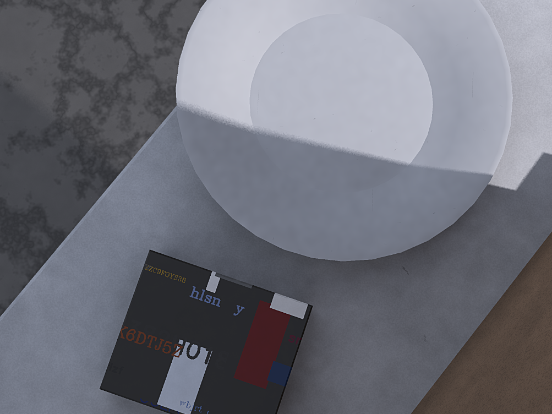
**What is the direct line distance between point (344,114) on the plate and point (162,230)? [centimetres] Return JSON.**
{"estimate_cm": 11.1}

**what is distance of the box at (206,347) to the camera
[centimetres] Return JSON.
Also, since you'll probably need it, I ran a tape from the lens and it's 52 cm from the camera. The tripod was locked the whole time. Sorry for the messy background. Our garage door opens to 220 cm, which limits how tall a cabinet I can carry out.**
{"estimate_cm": 52}

